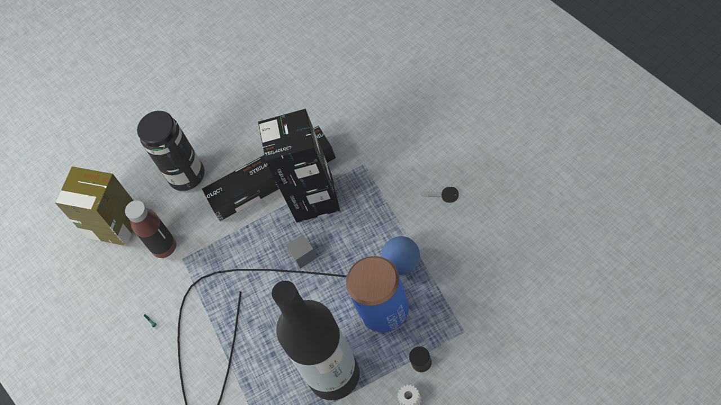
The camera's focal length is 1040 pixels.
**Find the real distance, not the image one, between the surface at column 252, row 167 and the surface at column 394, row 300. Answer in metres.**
0.35 m

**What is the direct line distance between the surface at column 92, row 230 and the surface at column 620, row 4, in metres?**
1.74 m

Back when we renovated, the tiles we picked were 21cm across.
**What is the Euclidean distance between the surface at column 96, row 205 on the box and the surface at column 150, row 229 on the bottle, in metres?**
0.09 m

